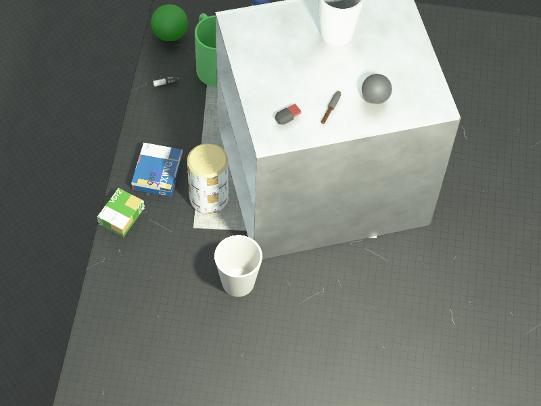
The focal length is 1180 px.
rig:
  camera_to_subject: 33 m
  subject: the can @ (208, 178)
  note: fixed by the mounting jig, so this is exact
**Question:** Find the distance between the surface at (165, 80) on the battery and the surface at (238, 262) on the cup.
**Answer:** around 0.4 m

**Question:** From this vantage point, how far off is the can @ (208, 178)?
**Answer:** That 33 m doesn't fit this picture. I'd estimate 1.89 m.

